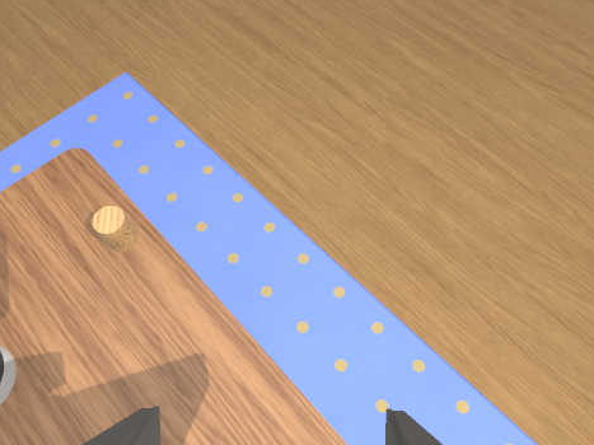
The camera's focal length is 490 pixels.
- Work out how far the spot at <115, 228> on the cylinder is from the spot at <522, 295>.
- 107.3 cm
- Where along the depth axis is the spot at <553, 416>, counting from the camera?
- 104.1 cm
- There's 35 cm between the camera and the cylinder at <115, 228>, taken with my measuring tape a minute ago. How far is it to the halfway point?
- 17.5 cm
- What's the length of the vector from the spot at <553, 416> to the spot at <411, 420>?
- 111.3 cm
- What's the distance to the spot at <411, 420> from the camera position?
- 13 cm
